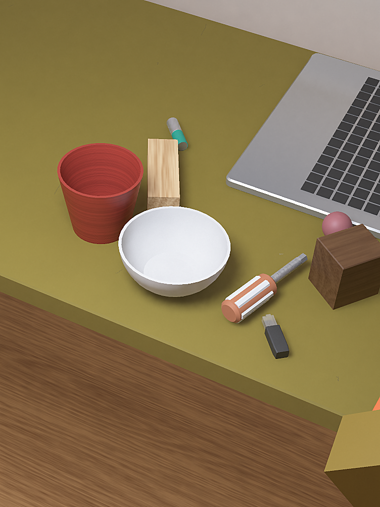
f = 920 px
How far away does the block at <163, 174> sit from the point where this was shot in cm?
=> approximately 103.1cm
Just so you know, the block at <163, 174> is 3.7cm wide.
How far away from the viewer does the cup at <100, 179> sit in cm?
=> approximately 104.7cm
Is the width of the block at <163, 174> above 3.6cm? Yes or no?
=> yes
